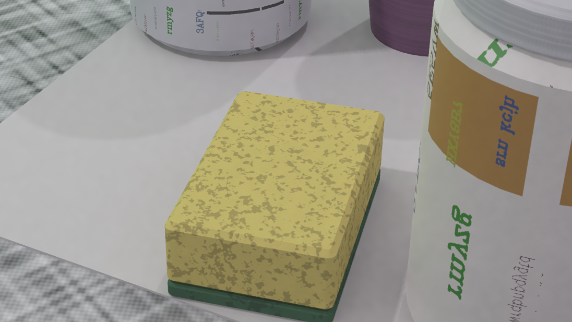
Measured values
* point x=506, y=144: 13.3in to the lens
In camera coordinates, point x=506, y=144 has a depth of 13.3in.
